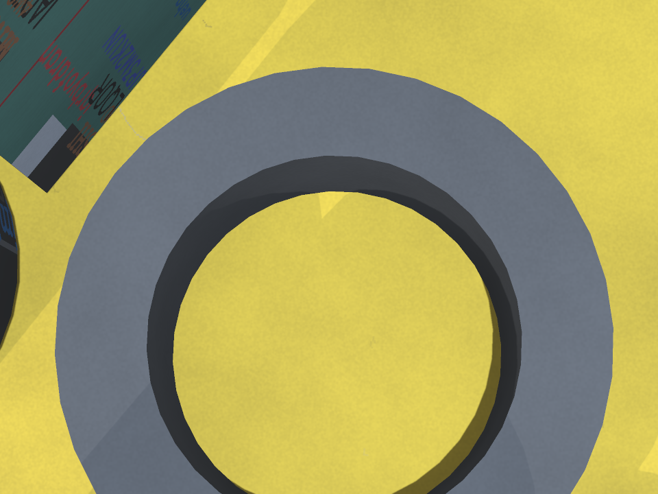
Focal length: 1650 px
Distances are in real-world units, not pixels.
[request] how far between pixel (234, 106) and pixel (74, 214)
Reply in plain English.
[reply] 6.5 cm
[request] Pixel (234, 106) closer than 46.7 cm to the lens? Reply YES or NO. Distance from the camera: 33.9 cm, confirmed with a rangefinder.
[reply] YES
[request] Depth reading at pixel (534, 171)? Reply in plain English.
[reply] 33.6 cm.
